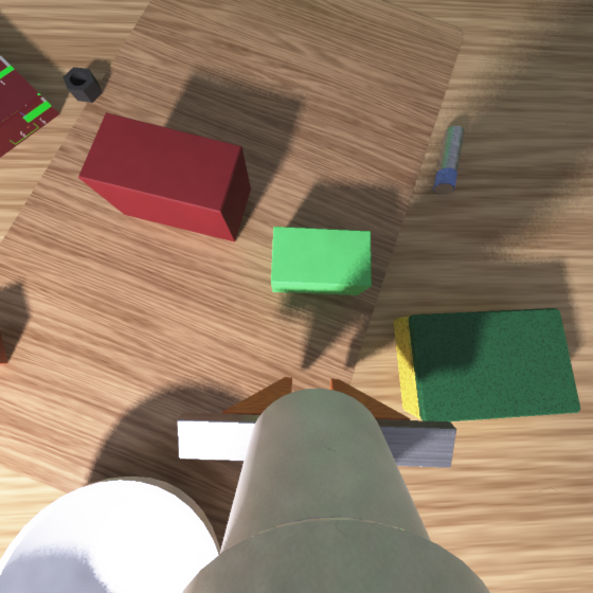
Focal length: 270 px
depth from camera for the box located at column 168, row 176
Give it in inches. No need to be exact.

Approx. 6 inches

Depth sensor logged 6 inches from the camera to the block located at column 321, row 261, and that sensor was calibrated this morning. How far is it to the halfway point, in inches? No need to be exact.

3 inches

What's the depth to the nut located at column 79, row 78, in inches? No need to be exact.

Approx. 8 inches

